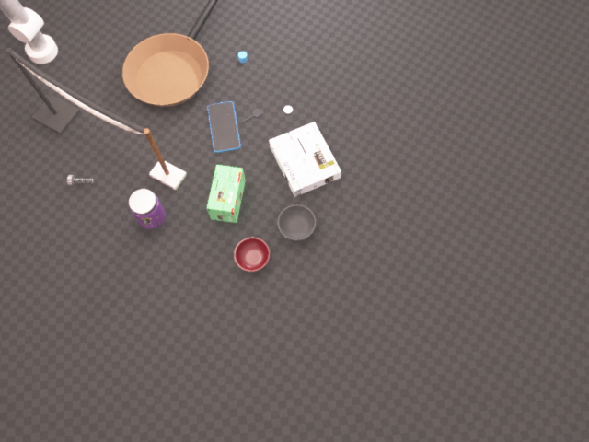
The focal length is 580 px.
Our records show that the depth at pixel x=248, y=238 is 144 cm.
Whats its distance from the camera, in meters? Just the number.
1.44
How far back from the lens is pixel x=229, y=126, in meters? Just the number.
1.59
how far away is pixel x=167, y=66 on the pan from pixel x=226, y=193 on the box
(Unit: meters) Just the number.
0.48
